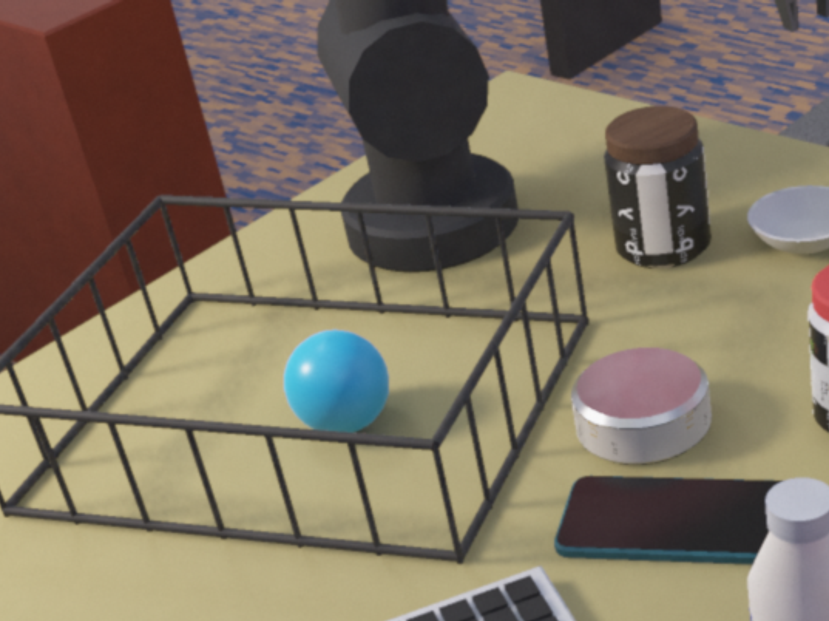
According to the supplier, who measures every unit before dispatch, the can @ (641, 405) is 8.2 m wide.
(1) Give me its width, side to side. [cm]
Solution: I think there's been a mix-up: it looks like 8.2 centimeters, not 8.2 m.
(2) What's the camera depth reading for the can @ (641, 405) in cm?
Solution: 100.9 centimeters
